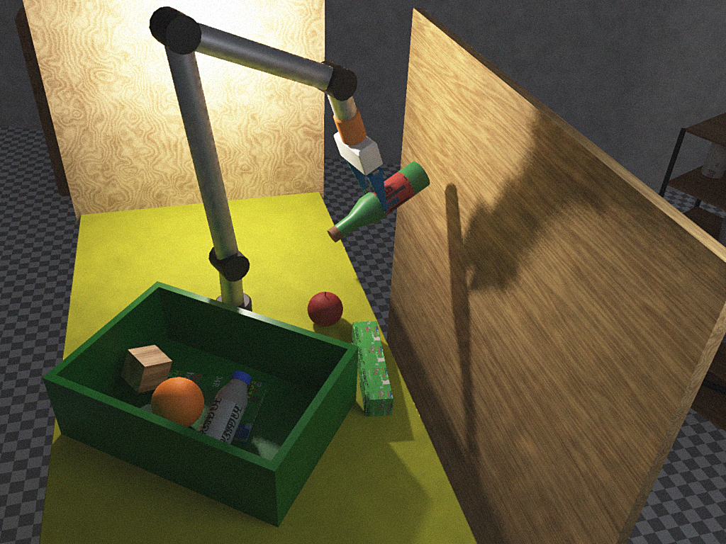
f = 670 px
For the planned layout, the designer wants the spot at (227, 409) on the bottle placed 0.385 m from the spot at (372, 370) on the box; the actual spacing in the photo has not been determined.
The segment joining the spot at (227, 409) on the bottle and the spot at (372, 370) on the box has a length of 0.251 m.
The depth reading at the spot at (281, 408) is 1.081 m.
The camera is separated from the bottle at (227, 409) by 0.987 m.
